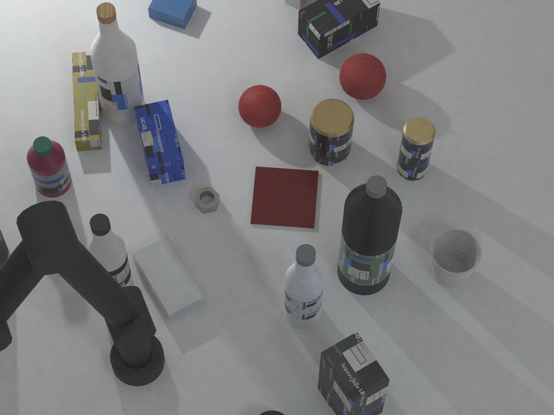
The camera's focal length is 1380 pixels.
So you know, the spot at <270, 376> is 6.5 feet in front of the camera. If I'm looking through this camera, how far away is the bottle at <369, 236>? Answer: 6.1 feet
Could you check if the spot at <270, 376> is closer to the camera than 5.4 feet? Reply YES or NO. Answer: NO
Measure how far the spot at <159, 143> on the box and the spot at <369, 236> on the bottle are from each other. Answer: 1.3 feet
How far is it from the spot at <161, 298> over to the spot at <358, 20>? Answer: 1.8 feet
